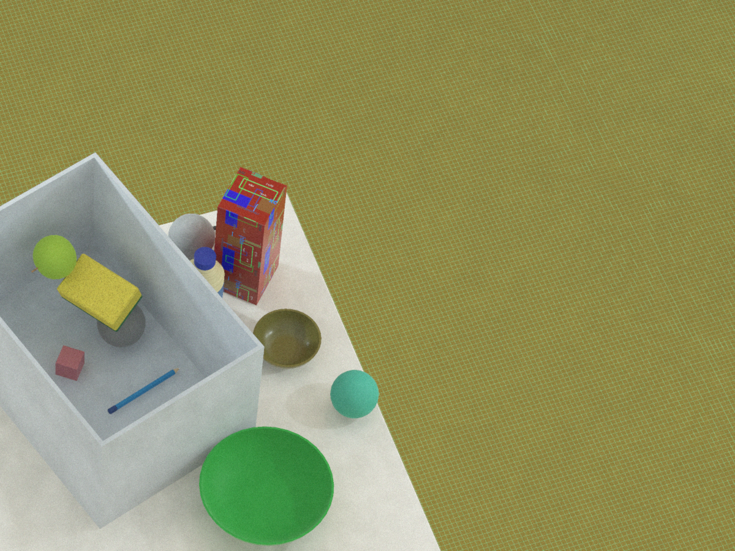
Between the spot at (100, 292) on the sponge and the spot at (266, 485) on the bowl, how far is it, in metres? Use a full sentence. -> Going straight from the spot at (266, 485) on the bowl to the spot at (100, 292) on the sponge covers 0.3 metres.
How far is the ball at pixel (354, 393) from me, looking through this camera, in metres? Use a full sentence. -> Relative to the camera, the ball at pixel (354, 393) sits at a depth of 4.1 metres.
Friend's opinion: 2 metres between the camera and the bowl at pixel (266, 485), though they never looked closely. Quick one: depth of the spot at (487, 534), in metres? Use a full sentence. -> The depth at the spot at (487, 534) is 5.1 metres.
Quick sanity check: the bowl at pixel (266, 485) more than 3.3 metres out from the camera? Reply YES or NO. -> YES
